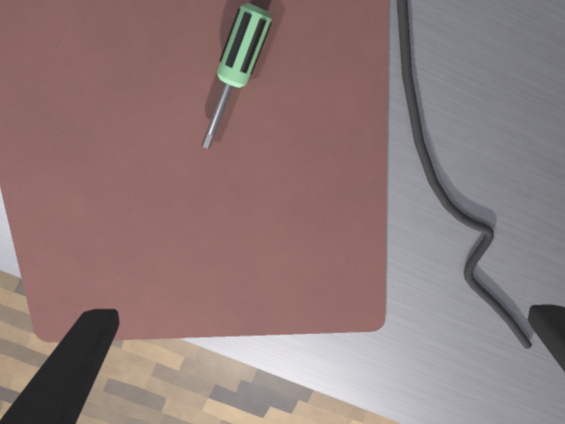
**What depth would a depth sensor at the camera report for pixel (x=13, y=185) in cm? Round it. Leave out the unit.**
38

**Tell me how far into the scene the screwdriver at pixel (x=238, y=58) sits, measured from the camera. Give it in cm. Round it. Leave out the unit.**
33

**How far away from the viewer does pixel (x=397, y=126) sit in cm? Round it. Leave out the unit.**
36

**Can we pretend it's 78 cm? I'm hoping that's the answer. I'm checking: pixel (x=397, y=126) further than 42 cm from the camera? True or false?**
false

